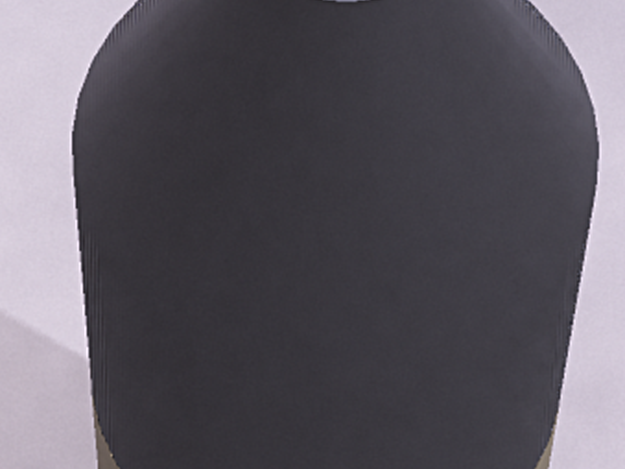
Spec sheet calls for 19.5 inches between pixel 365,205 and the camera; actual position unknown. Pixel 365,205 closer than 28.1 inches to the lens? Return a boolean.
true
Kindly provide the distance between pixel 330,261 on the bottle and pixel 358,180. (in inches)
0.6 inches
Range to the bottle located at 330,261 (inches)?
20.4 inches
